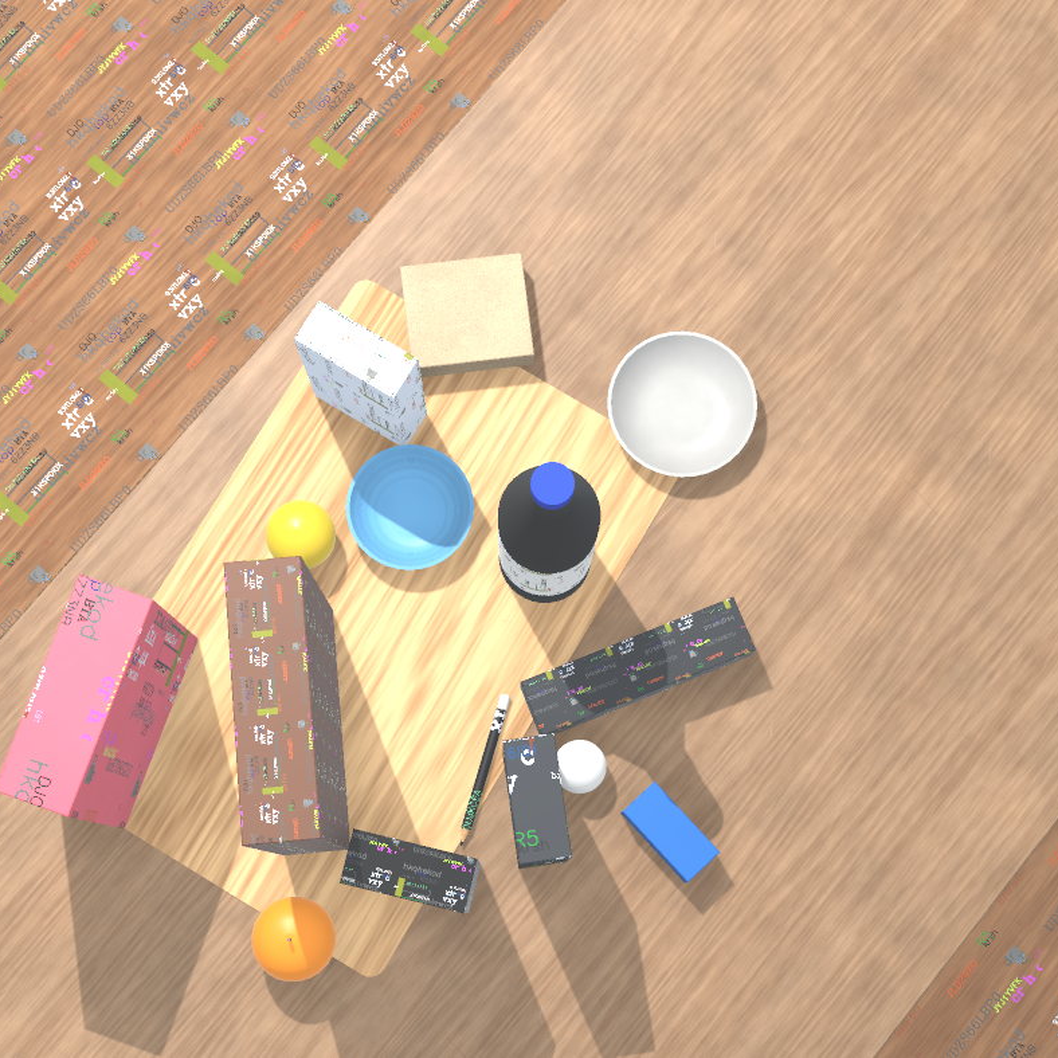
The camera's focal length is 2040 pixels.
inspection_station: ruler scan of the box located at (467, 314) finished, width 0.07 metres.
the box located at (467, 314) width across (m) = 0.07
